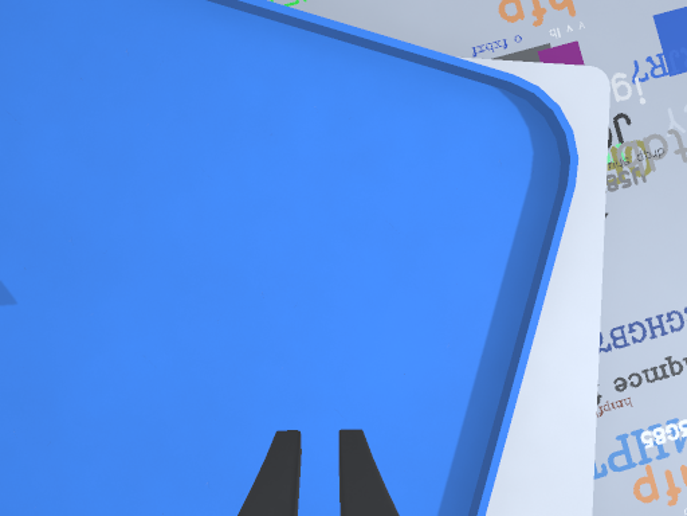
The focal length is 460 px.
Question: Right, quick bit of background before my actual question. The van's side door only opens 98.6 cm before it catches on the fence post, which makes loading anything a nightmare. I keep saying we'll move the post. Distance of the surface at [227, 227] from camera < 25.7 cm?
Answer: yes

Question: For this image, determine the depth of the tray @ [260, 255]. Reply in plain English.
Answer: It's roughly 20.1 cm from the lens.

